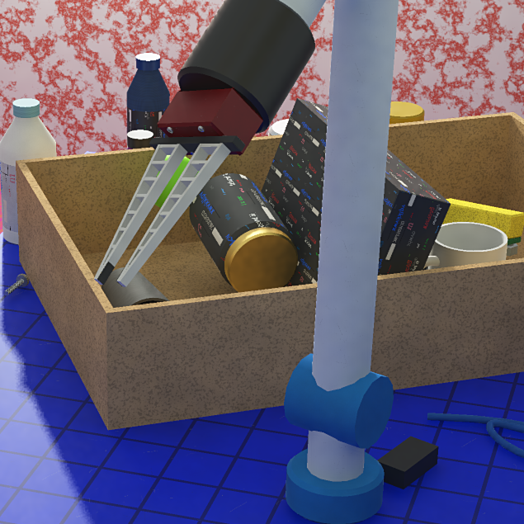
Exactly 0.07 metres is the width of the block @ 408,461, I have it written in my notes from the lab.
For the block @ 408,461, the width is 0.07 metres.
